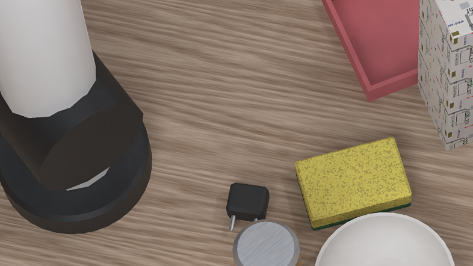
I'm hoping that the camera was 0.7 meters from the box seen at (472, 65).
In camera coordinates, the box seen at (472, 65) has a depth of 1.6 meters.
